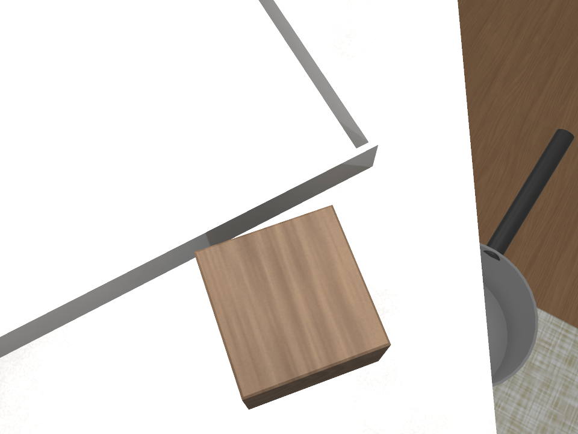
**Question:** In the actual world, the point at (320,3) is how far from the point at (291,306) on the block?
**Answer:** 160 millimeters

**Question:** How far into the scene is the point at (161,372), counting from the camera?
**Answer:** 249 millimeters

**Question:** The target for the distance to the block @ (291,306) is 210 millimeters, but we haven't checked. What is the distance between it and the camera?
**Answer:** 221 millimeters

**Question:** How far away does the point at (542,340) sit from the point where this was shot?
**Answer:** 797 millimeters

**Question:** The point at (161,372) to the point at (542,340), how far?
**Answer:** 661 millimeters

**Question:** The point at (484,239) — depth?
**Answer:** 1490 millimeters

